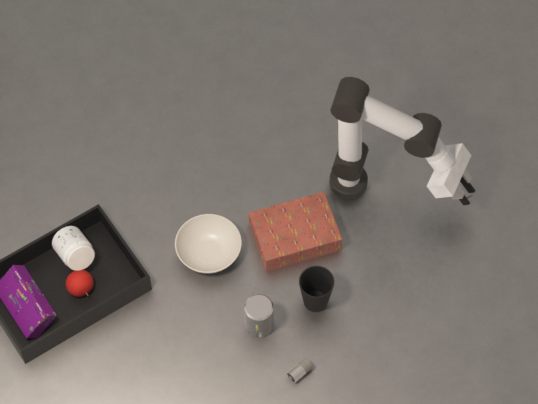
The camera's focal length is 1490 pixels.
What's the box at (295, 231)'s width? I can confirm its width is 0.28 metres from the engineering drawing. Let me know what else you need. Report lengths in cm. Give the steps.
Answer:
Actual size = 28.0 cm, as given
So the width is 28.0 cm.
